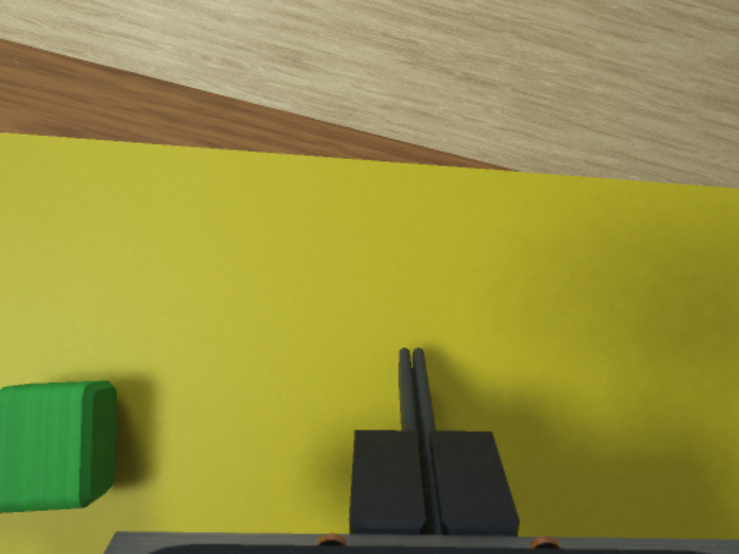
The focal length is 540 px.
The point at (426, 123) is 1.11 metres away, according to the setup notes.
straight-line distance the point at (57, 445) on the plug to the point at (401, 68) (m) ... 1.11
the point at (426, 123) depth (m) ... 1.11
